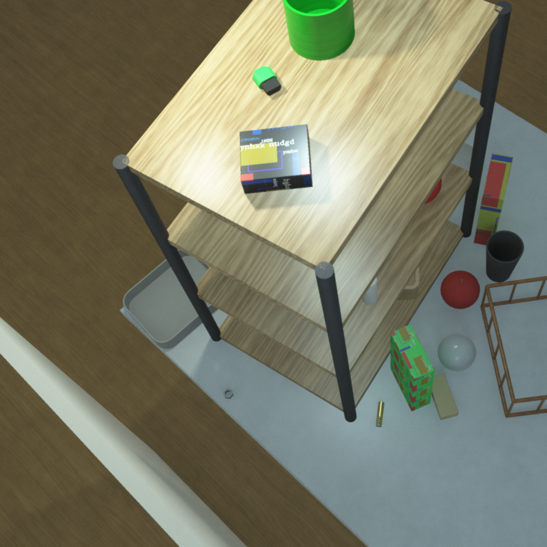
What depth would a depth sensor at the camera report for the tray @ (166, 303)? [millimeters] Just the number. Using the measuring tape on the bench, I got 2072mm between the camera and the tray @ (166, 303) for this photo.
2072
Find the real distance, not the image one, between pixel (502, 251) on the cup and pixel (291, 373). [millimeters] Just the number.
592
